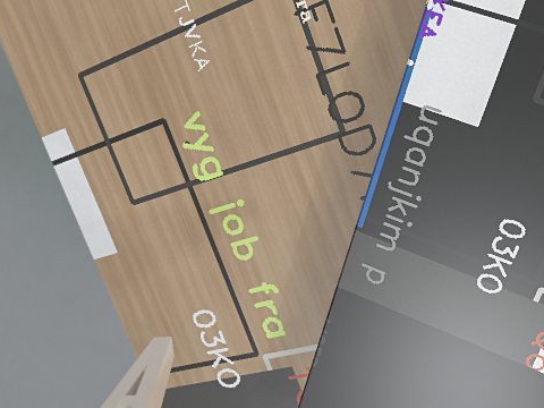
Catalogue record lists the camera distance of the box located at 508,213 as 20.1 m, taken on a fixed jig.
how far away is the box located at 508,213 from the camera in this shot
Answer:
I think there's been a mix-up: it looks like 20.1 cm, not 20.1 m.
